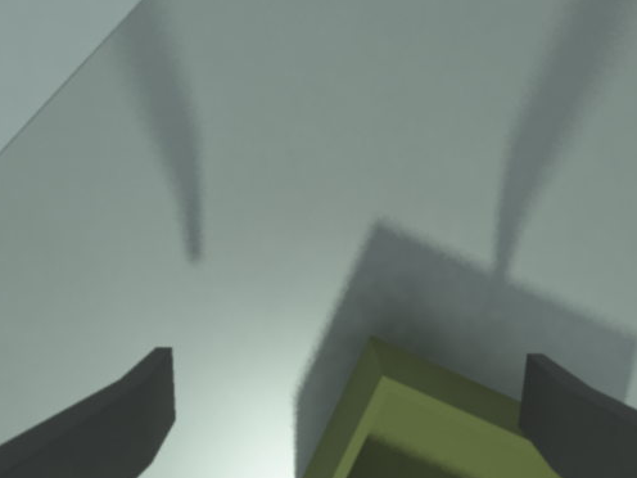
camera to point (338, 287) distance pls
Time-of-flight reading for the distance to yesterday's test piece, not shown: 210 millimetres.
Somewhere near 144 millimetres.
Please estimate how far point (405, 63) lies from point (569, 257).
Around 86 millimetres, point to point.
